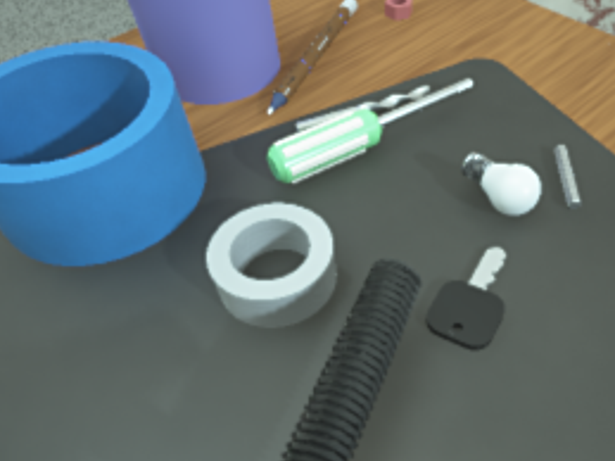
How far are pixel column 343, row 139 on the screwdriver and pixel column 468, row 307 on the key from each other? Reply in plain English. Straight-line distance, pixel column 343, row 139 on the screwdriver to pixel column 468, row 307 on the key: 10.4 cm.
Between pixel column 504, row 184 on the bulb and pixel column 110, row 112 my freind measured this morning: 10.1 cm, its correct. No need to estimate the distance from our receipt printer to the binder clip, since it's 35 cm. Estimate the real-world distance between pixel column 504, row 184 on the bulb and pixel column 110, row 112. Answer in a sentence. The Euclidean distance from pixel column 504, row 184 on the bulb to pixel column 110, row 112 measures 10.1 cm.
